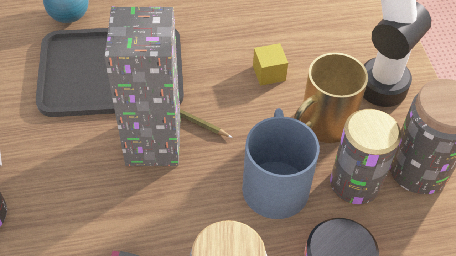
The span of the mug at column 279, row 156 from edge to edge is 3.3 inches.
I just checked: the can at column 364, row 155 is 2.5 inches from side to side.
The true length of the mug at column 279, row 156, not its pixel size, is 5.1 inches.
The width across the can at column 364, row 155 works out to 2.5 inches.
